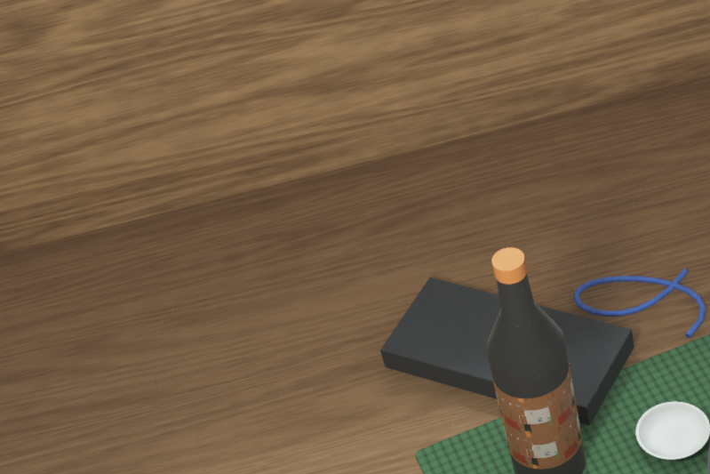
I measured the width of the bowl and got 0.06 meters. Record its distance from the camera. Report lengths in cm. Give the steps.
Physical span = 6.0 cm (your figure)
Edges: (636, 430), (709, 430)
Apparent span = 709 − 636 = 73 px
Focal length ≈ 1640 px
Depth = focal length × physical span ÷ apparent span = 1640 × 6.0 ÷ 73 = 134.8 cm
